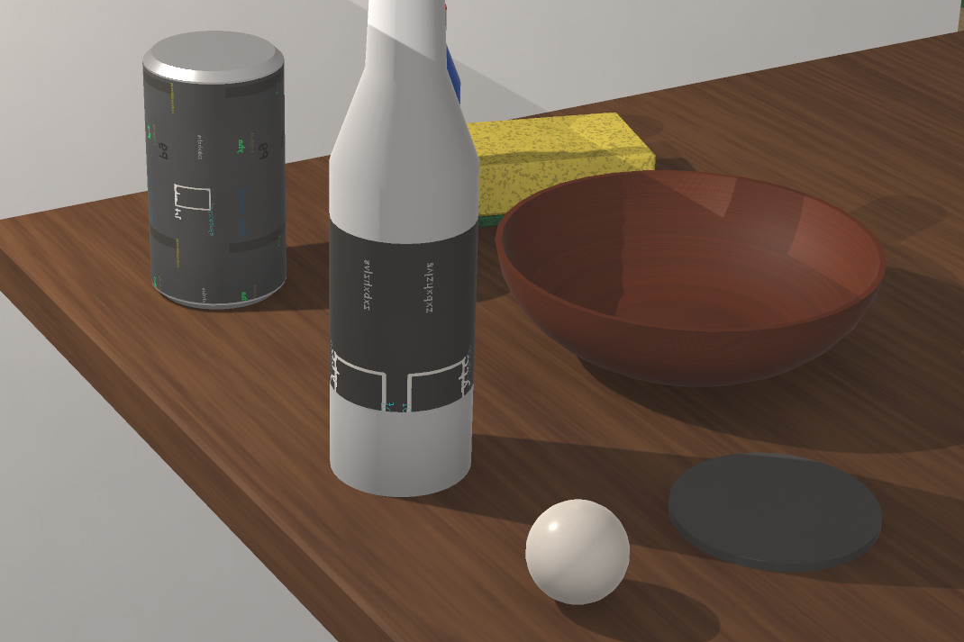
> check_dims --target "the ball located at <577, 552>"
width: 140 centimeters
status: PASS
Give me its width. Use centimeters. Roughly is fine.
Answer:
About 4 centimeters, going by the photo. Is 140 centimeters a typo?
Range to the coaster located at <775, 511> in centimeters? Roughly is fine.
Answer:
89 centimeters.
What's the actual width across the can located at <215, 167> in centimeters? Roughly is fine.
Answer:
7 centimeters.
